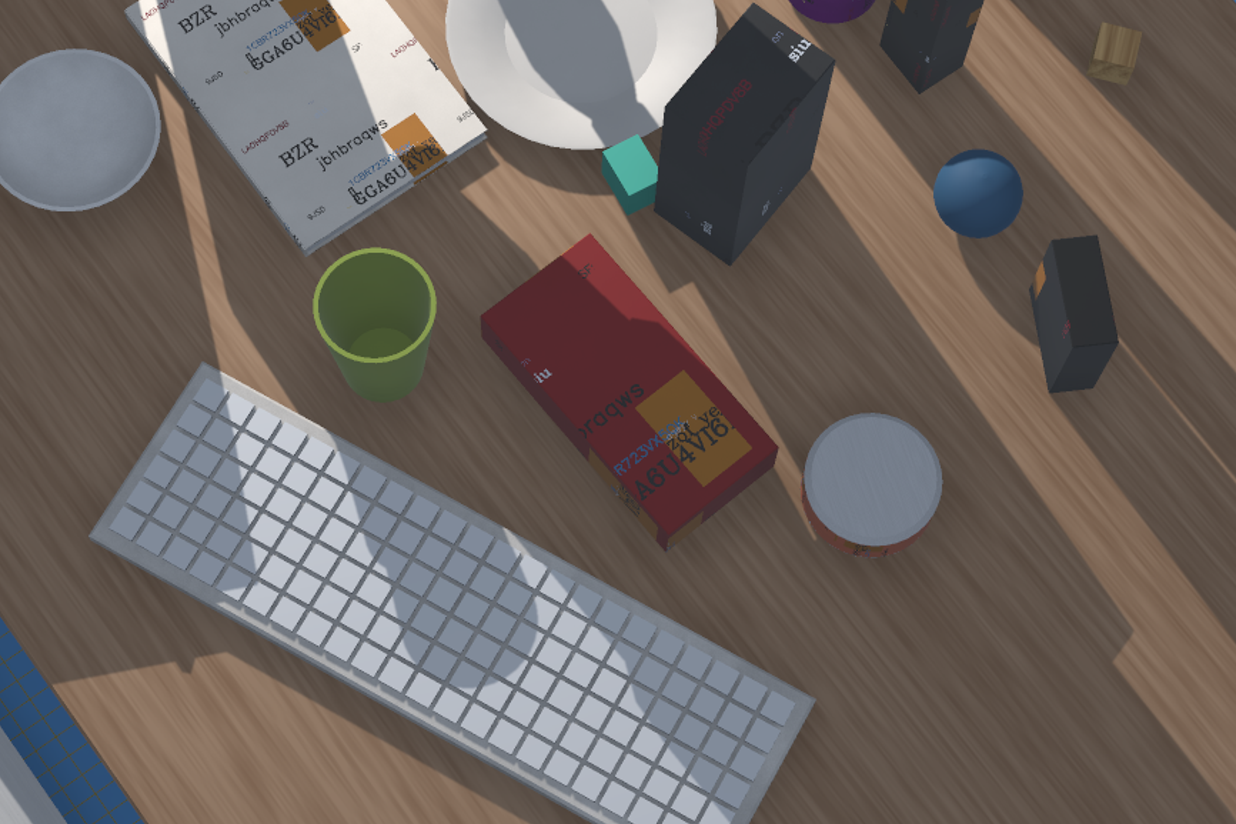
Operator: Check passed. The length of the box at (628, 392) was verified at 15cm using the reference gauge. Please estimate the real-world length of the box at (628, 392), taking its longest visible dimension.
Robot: 15cm
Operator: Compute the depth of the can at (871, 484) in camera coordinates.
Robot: 140cm
